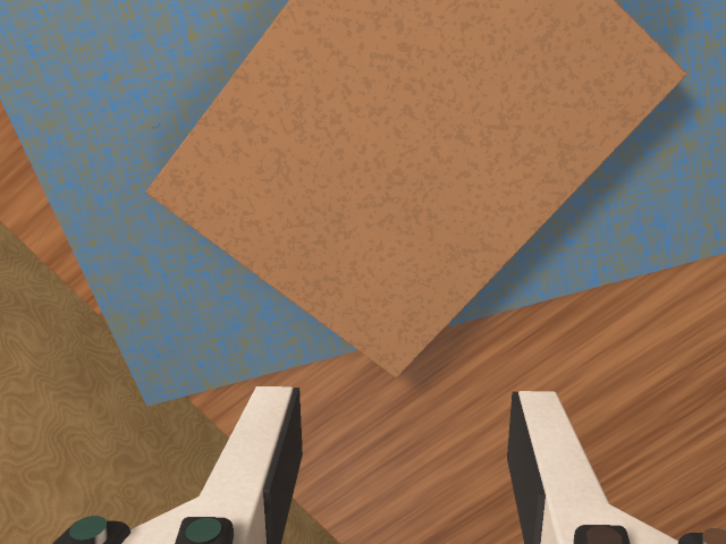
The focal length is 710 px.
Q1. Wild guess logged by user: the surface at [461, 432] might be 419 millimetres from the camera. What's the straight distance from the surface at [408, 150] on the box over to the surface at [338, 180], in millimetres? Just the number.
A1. 41

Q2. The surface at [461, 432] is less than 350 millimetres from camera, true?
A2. No

